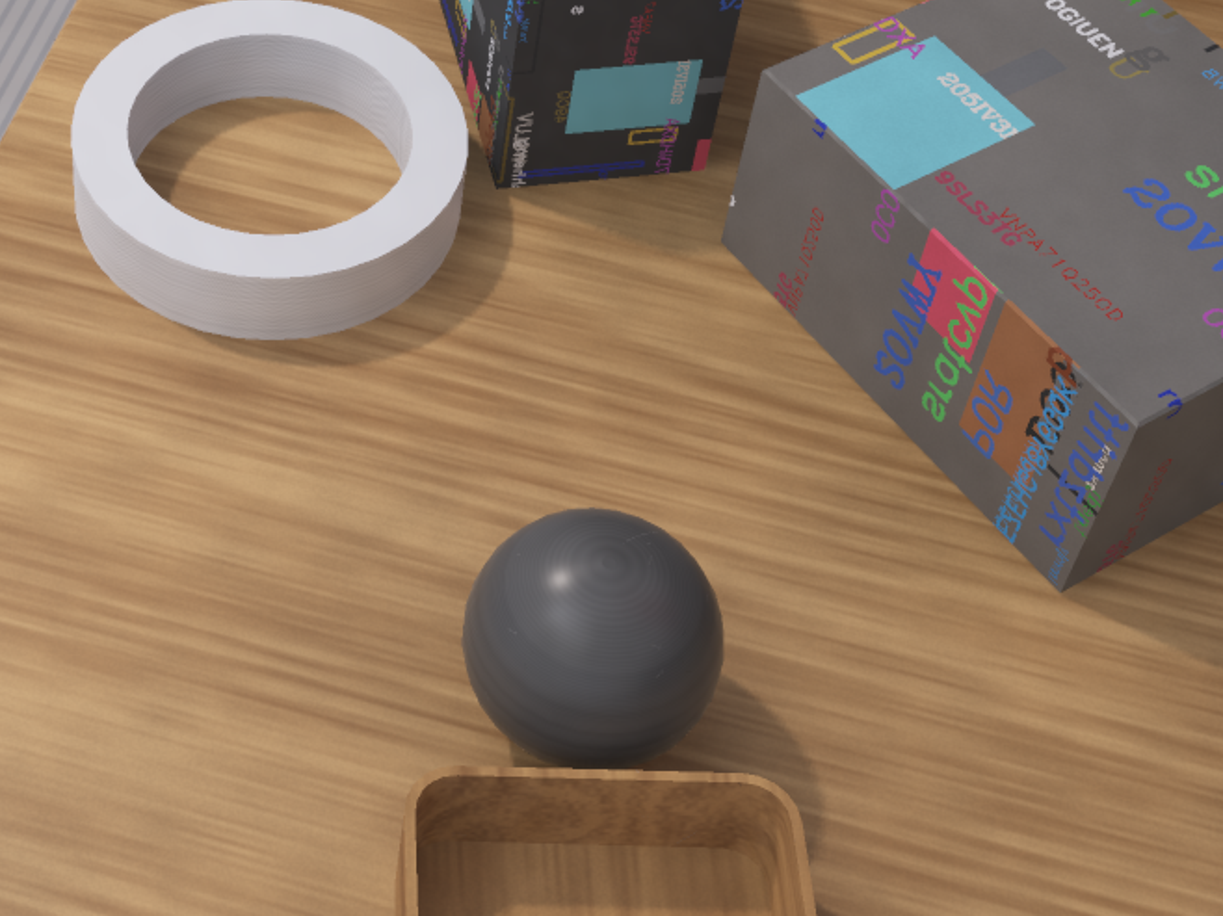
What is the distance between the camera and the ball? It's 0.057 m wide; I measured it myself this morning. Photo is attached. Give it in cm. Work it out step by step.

True size = 5.7 cm (given)
Edges: (463, 638), (723, 638)
Size in the image = 723 - 463 = 260 px
Focal length ≈ 2370 px
Distance = focal length × true size / size in the image = 2370 × 5.7 / 260 = 52.0 cm
